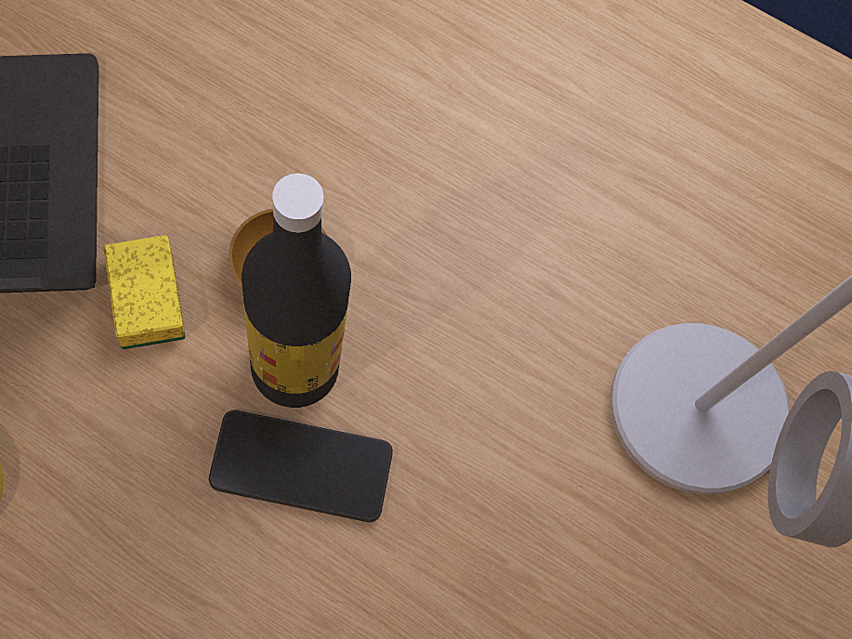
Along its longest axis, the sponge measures 9.2 centimeters.
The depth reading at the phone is 87.1 centimeters.
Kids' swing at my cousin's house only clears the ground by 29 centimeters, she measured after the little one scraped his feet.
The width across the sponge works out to 5.6 centimeters.
